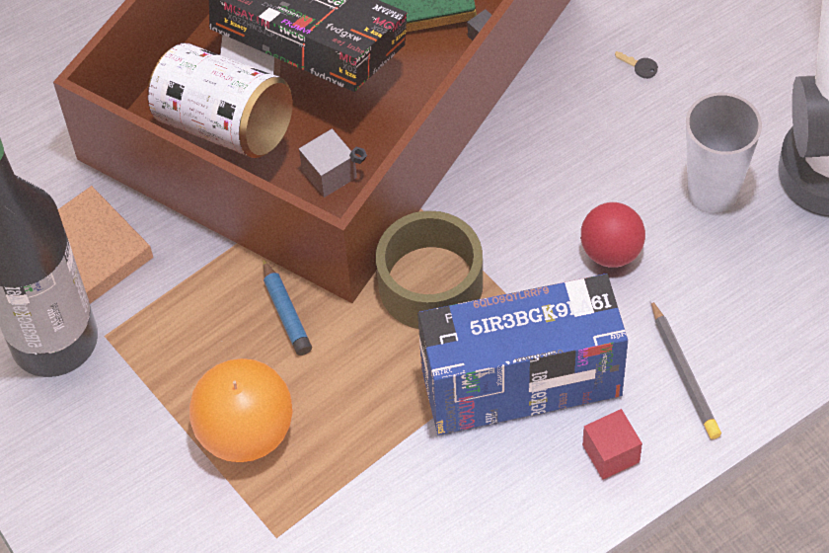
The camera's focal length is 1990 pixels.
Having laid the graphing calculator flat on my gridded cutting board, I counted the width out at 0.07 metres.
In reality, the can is 0.07 metres wide.
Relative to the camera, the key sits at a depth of 1.88 metres.
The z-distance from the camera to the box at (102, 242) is 1.75 metres.
